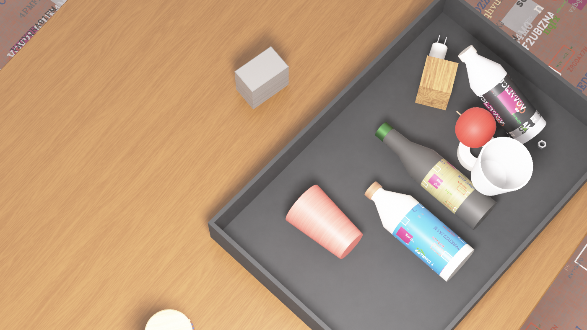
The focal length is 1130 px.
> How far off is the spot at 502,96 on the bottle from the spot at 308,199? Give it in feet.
1.2 ft
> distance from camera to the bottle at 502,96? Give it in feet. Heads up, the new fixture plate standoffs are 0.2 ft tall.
6.2 ft
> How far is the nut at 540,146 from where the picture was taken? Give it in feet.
6.4 ft
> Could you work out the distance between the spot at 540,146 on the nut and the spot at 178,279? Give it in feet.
2.2 ft
